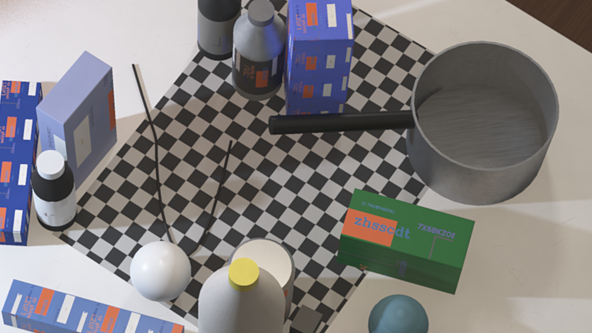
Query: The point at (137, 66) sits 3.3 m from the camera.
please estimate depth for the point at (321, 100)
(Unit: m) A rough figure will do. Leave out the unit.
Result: 3.2
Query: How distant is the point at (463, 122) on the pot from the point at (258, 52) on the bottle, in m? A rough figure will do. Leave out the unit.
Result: 0.4
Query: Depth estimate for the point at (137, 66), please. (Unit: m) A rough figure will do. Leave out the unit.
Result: 3.3
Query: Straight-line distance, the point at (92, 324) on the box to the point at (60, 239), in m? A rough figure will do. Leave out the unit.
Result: 0.2
